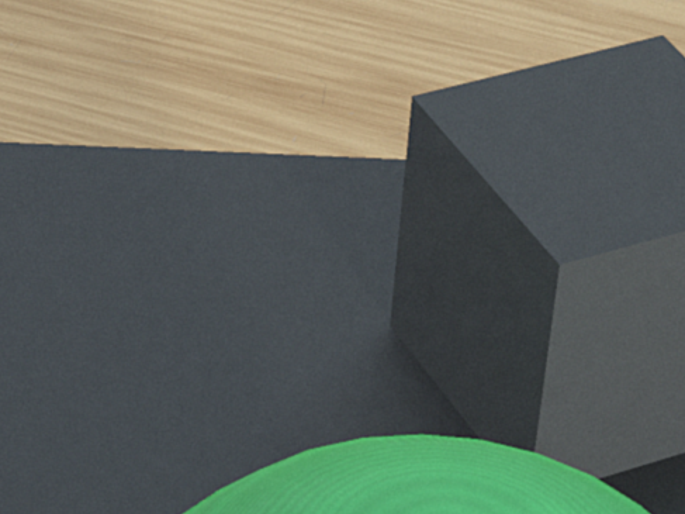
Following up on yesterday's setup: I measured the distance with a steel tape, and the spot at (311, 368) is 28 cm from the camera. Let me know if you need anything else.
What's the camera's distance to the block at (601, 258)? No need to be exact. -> 25 cm
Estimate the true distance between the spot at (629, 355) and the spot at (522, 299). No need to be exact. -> 1 cm
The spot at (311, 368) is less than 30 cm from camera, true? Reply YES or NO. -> YES
